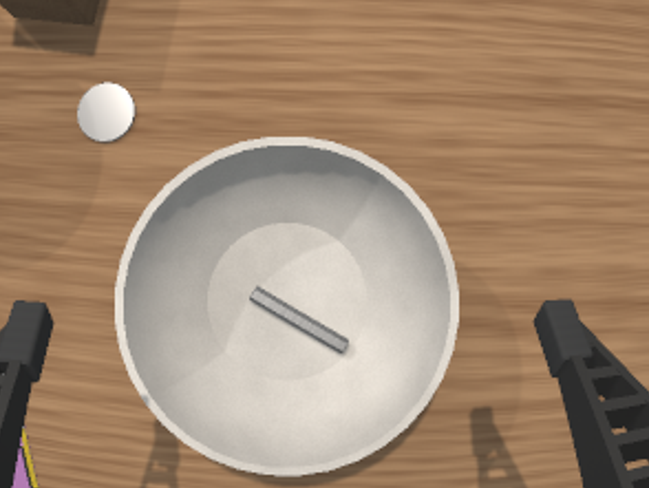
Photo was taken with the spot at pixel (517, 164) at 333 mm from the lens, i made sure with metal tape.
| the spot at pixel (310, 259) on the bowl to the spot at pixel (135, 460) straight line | 147 mm |
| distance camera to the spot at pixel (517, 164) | 333 mm |
